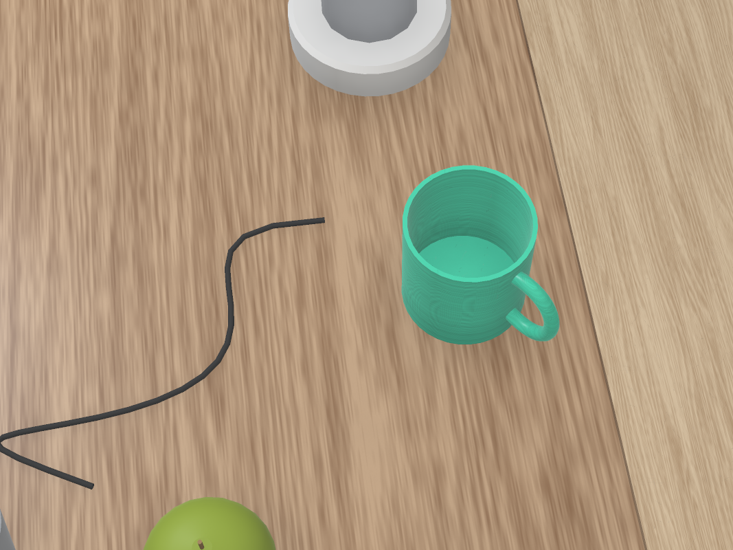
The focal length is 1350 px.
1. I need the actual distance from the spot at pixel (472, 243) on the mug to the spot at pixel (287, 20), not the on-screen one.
23.9 centimeters
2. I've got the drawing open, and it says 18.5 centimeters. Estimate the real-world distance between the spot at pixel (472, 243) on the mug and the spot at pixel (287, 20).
18.5 centimeters
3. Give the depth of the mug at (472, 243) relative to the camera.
71.8 centimeters
